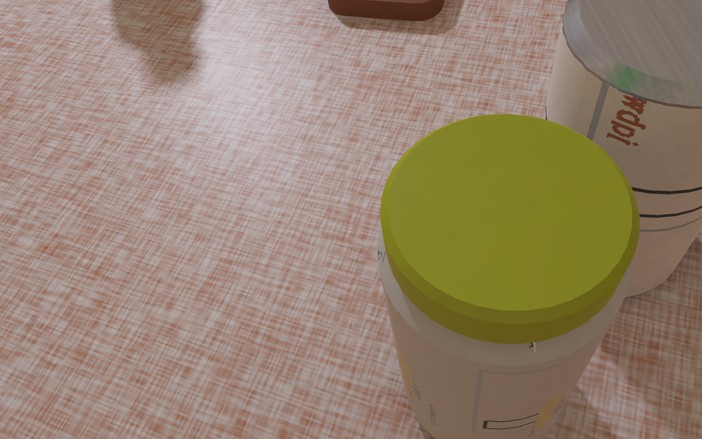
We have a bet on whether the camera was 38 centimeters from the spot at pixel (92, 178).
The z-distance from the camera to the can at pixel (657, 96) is 15.1 centimeters.
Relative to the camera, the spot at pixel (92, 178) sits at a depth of 32.6 centimeters.
